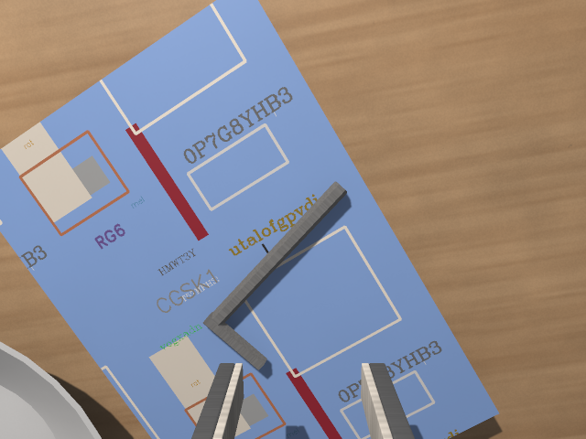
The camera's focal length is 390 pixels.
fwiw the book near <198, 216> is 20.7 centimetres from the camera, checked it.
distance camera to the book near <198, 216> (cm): 20.7
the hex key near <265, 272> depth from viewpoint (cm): 20.3
